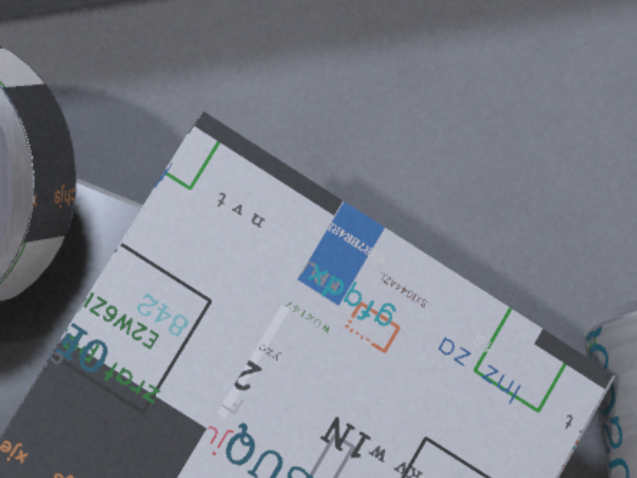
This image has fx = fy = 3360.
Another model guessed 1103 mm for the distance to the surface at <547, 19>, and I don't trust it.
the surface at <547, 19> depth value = 1102 mm
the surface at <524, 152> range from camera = 1092 mm
